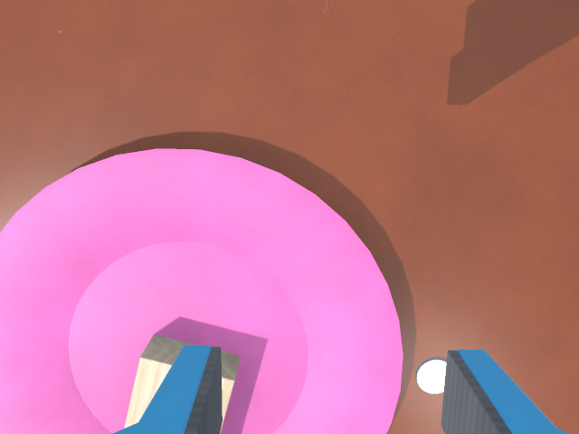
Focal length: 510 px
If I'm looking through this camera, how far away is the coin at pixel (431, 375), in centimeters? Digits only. 26.1
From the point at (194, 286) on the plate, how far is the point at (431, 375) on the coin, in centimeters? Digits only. 12.9
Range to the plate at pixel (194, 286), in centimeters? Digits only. 25
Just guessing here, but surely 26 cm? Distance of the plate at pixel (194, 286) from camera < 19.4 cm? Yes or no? no
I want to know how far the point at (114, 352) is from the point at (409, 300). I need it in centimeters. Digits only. 15.1
